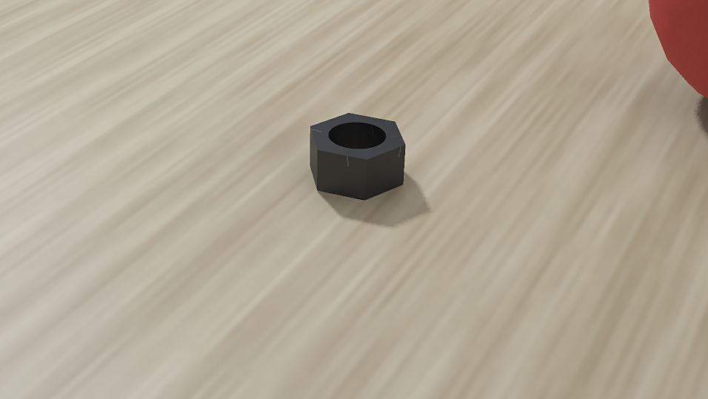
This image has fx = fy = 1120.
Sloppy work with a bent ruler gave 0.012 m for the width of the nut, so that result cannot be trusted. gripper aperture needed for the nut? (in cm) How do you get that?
Distance from the camera ≈ 24.1 cm
Edge pixels: (310, 154), (403, 159)
Size in pixels = √((403 - 310)² + (159 - 154)²) = 93 px
True size = distance from the camera · size in pixels / focal length = 24.1 · 93 / 1120 = 2.0 cm
